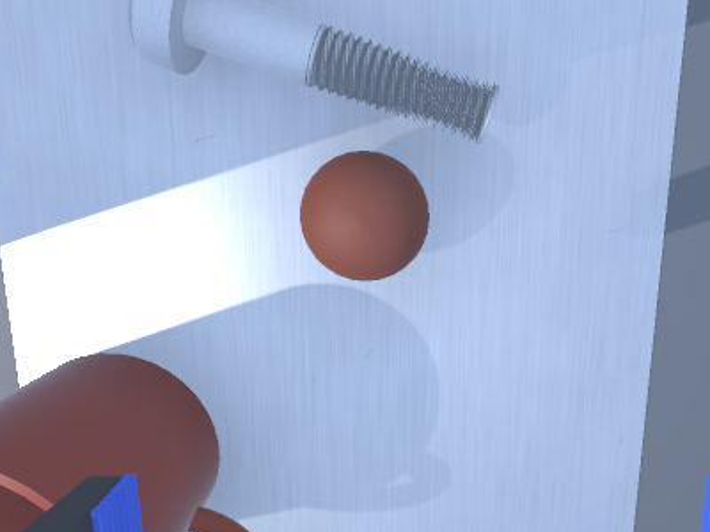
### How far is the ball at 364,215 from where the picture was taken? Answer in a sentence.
The ball at 364,215 has a depth from the camera of 19.4 centimeters.

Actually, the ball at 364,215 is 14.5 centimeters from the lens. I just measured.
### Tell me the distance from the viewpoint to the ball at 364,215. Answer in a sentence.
The camera is separated from the ball at 364,215 by 14.5 centimeters.

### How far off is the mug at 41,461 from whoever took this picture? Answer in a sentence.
The camera is separated from the mug at 41,461 by 13.2 centimeters.

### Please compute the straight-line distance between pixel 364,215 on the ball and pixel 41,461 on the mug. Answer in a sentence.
From pixel 364,215 on the ball to pixel 41,461 on the mug it is 8.3 centimeters.

